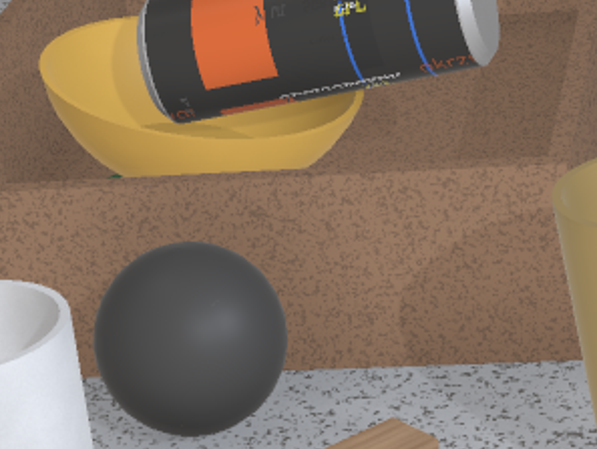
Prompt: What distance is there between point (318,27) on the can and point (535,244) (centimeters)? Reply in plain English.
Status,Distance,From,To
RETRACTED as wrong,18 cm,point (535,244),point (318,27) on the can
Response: Straight line: 13.9 cm.

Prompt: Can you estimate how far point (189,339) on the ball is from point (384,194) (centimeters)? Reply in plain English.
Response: 9.2 cm or so.

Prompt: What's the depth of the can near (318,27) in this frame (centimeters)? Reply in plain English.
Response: Roughly 99.5 cm from the viewpoint.

